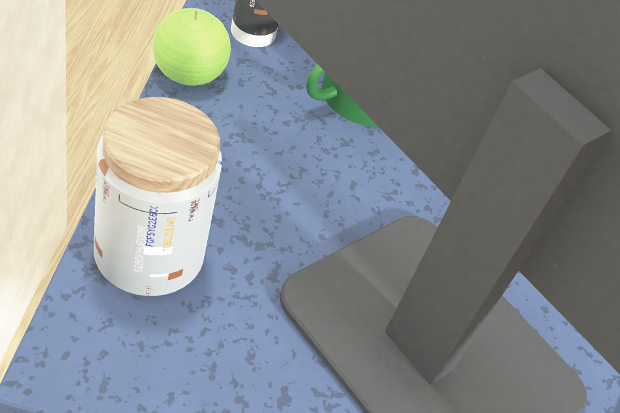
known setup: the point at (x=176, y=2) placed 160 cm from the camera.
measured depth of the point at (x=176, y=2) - 160 cm
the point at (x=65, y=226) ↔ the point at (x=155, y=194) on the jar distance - 83 cm
